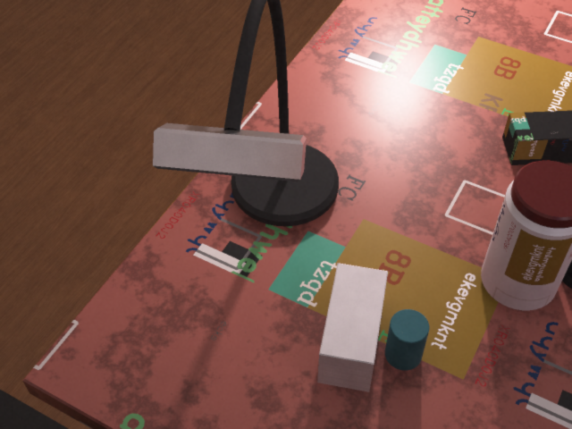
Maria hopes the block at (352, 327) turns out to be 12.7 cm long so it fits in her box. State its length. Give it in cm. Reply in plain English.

Estimated 11.1 cm.

